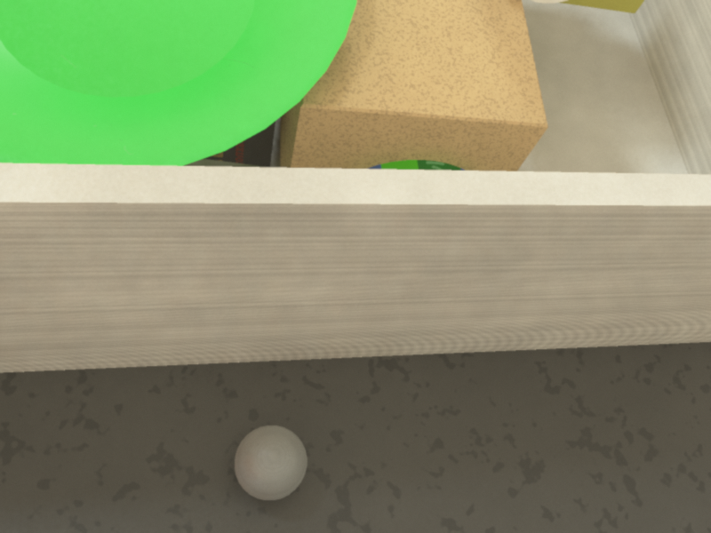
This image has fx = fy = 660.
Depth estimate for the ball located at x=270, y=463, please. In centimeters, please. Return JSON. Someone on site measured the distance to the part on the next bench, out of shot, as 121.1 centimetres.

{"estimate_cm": 22}

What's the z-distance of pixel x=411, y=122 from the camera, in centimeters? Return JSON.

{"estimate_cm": 21.7}

